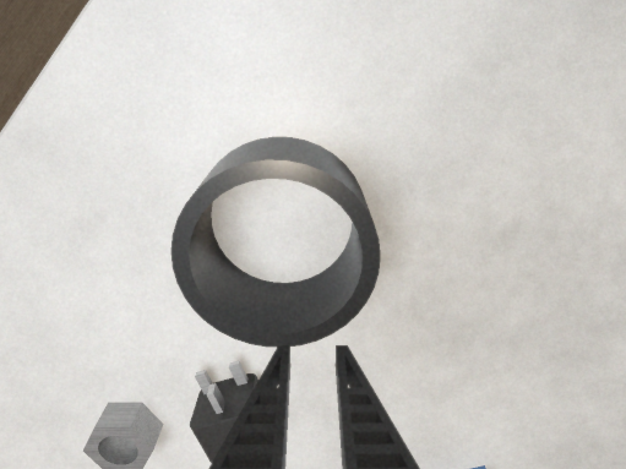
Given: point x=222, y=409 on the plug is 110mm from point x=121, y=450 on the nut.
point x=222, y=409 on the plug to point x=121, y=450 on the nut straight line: 110mm
